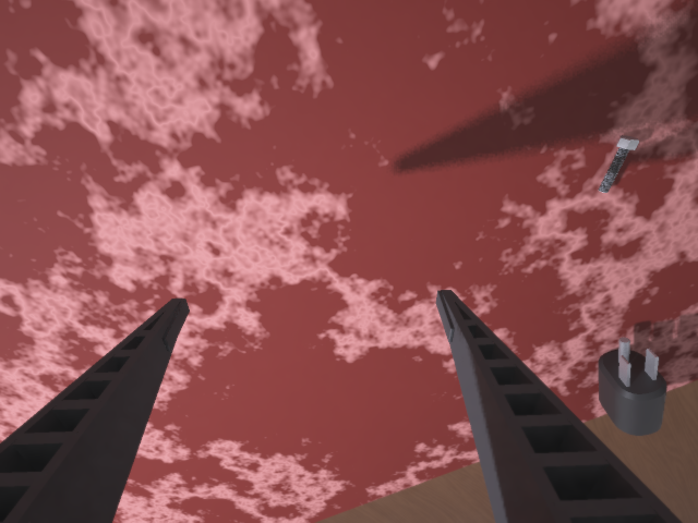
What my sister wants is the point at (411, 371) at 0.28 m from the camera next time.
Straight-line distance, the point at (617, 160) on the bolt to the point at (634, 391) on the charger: 0.12 m.
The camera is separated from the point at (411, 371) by 0.22 m.
